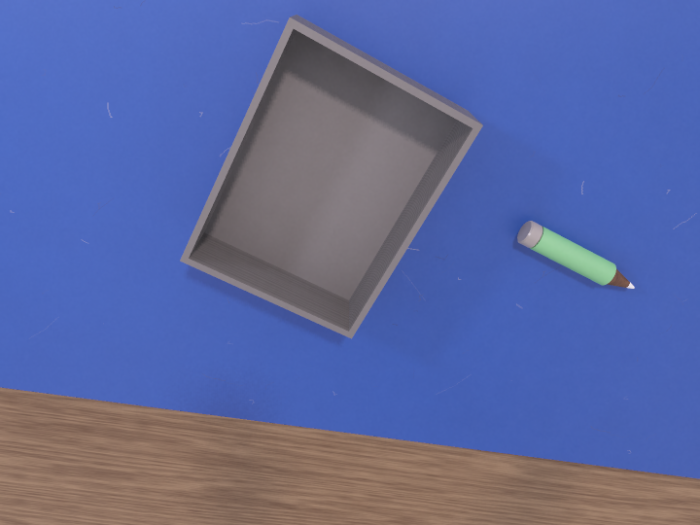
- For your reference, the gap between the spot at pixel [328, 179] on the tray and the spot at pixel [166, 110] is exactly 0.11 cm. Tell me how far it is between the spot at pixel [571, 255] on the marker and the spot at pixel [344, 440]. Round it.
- 1.02 meters
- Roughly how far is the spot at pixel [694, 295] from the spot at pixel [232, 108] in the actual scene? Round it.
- 0.35 meters
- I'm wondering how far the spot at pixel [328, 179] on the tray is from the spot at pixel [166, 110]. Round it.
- I think there's been a mix-up: it looks like 0.11 meters, not 0.11 cm.
